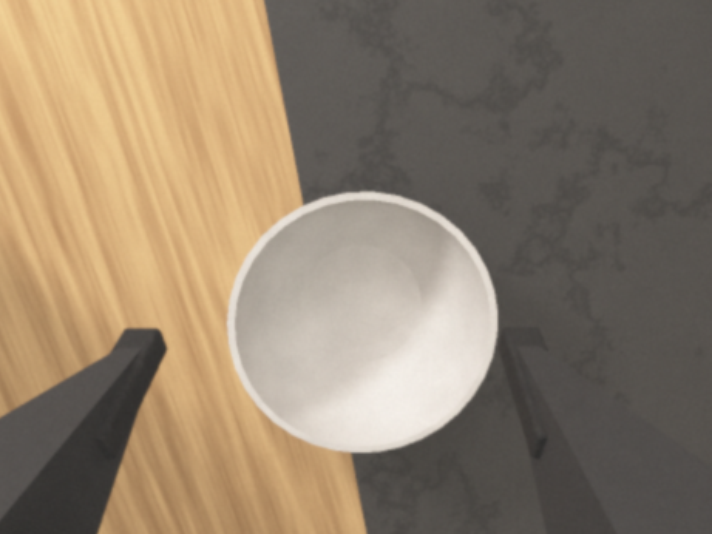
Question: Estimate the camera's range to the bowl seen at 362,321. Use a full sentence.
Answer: The distance from the camera to the bowl seen at 362,321 is 242mm.

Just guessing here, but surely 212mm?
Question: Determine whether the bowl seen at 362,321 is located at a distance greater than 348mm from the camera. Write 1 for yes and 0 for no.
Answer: 0

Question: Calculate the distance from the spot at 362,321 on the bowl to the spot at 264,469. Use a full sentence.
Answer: The spot at 362,321 on the bowl and the spot at 264,469 are 102mm apart.

